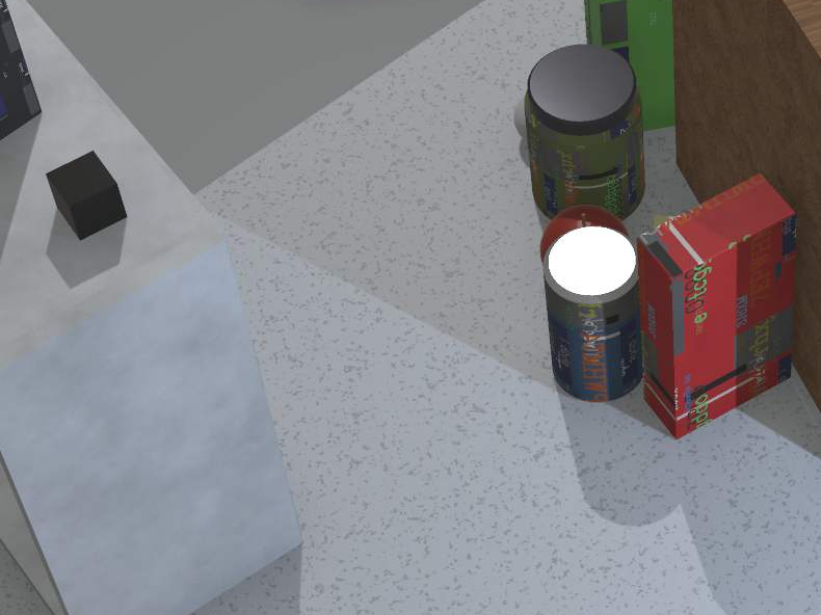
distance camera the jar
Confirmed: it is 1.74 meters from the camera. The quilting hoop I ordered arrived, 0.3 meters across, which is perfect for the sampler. 1.74 meters
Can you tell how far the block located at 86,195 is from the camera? 1.4 meters
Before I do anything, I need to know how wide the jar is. 0.08 meters
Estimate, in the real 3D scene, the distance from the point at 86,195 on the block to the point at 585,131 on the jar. 0.44 meters
